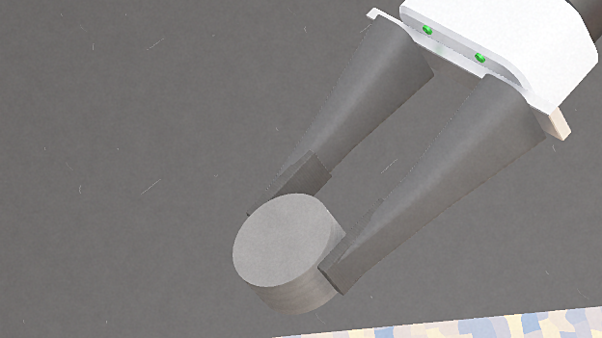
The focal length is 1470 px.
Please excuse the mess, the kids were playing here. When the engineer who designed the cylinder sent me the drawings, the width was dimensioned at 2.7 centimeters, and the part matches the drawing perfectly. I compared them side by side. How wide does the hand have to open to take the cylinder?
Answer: 2.7 centimeters
